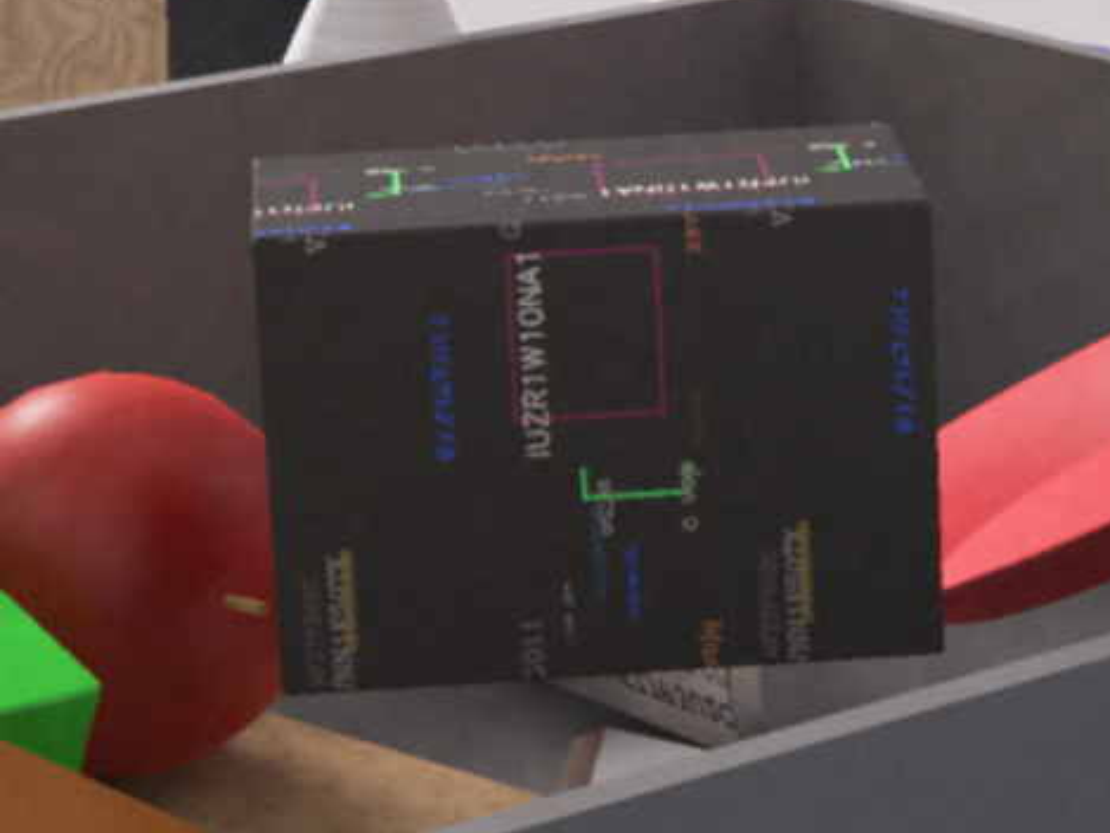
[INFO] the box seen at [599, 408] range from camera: 886 millimeters
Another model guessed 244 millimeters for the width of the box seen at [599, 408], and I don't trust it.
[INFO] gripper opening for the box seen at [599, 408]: 114 millimeters
